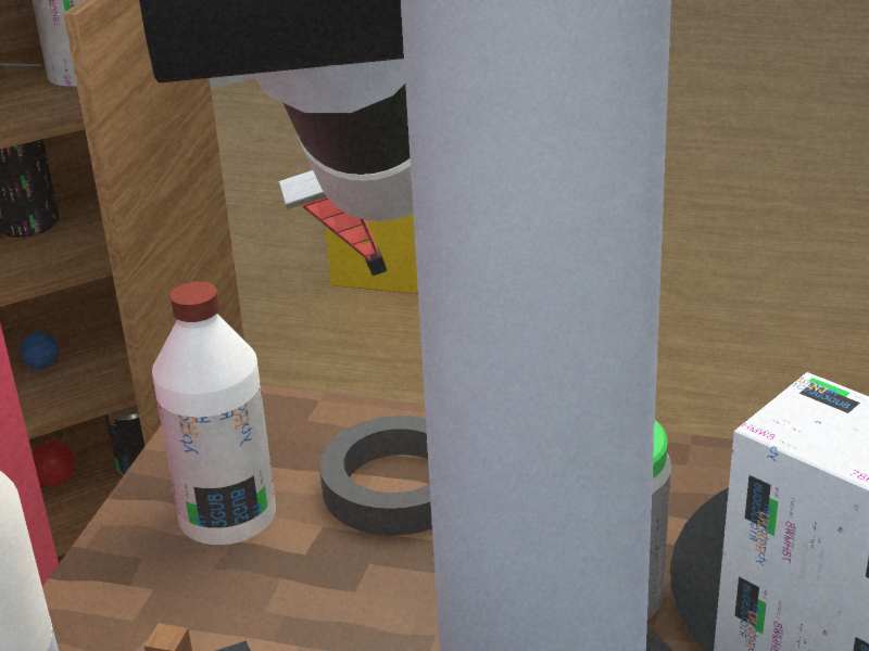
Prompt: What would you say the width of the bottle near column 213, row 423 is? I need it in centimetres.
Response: 6.7 cm.

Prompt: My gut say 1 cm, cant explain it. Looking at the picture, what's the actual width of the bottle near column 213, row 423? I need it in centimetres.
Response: 6.7 cm.

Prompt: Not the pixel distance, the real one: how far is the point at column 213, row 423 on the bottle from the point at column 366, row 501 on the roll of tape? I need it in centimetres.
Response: 12.3 cm.

